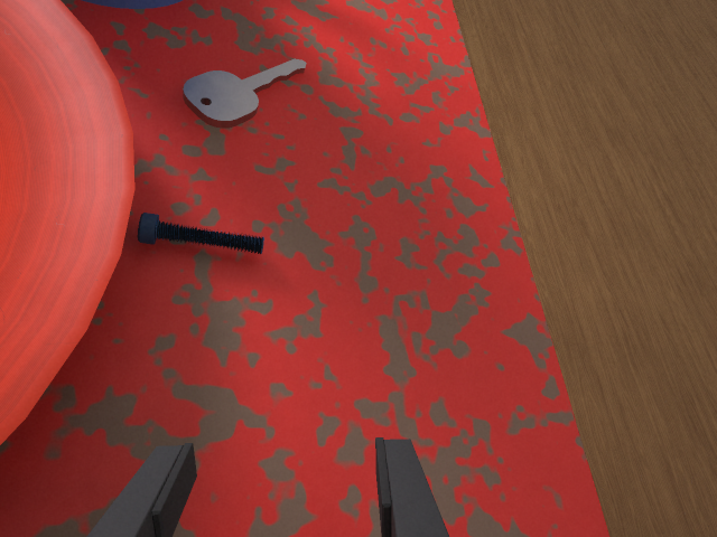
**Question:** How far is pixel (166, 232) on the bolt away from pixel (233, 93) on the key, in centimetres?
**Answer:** 7.2 cm or so.

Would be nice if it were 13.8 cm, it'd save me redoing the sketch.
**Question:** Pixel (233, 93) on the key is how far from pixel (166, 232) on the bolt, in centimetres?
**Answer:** Somewhere around 7.2 cm.

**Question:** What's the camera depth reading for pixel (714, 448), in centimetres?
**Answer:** Close to 121.7 cm.

